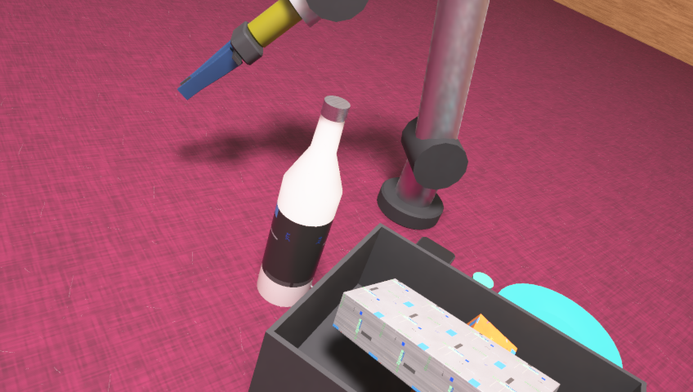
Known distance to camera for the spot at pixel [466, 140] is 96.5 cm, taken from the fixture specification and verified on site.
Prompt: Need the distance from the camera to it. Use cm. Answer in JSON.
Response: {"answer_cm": 96.5}

